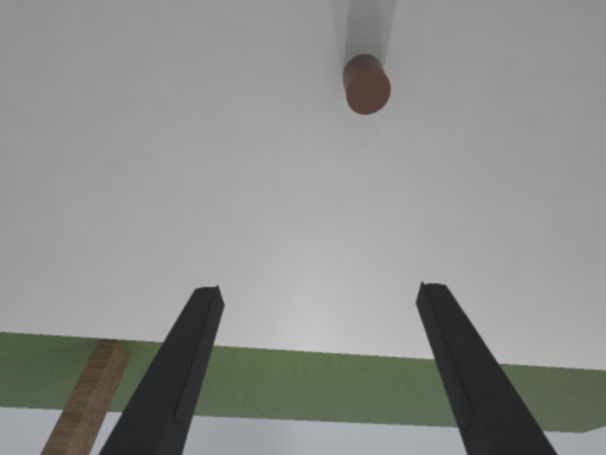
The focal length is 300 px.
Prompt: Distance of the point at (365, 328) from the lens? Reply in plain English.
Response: Relative to the camera, the point at (365, 328) sits at a depth of 405 millimetres.

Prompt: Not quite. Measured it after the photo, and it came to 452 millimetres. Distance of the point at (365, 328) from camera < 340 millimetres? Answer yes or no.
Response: no

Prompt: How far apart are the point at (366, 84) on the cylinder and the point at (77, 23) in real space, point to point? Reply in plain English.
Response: Taking depth into account, the point at (366, 84) on the cylinder and the point at (77, 23) are 179 millimetres apart.

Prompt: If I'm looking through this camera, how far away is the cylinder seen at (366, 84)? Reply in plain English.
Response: The camera is separated from the cylinder seen at (366, 84) by 179 millimetres.

